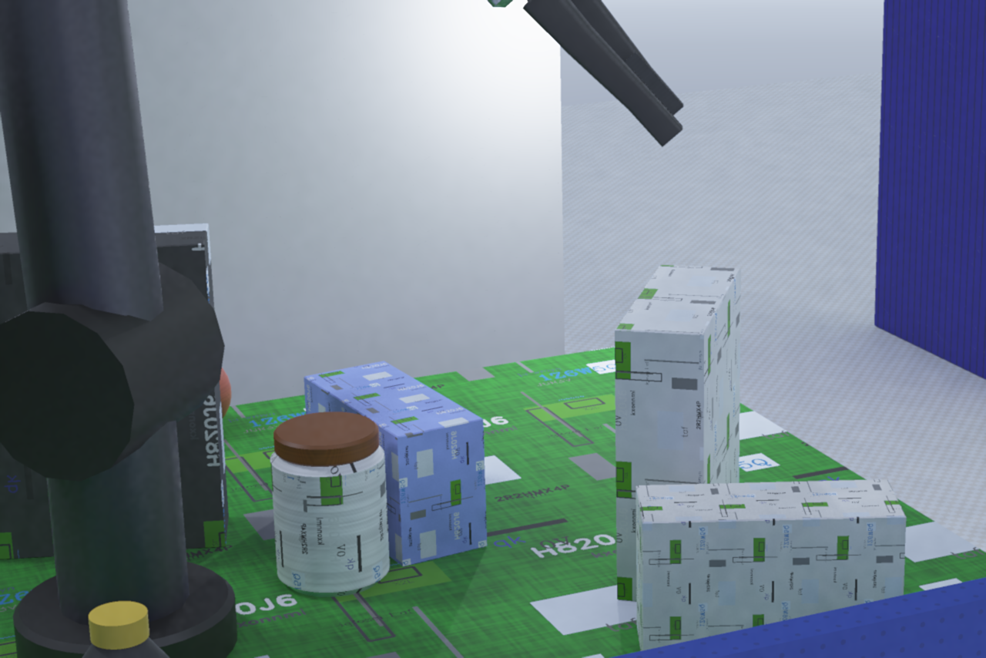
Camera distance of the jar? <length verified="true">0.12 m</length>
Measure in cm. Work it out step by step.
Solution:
Physical size = 12.0 cm, as given
Edge pixels: (324, 412), (336, 595)
Size in pixels = sqrt((336 - 324)^2 + (595 - 412)^2) = 183 px
Focal length: about 2060 px
Depth = focal length * physical size / size in pixels = 2060 * 12.0 / 183 = 135.1 cm
